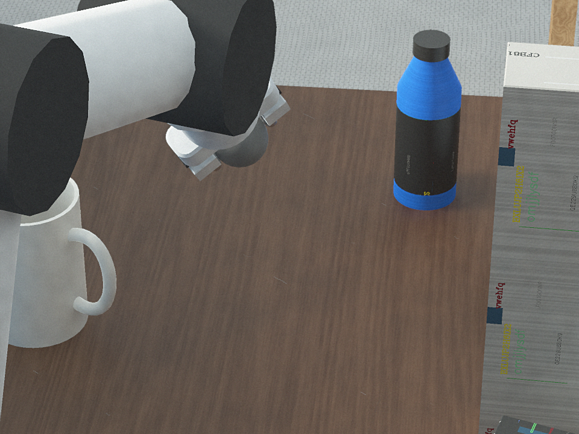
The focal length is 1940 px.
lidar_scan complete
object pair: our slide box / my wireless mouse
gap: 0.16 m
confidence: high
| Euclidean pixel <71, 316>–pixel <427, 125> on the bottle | 0.3 m |
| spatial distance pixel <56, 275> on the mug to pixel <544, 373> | 0.4 m |
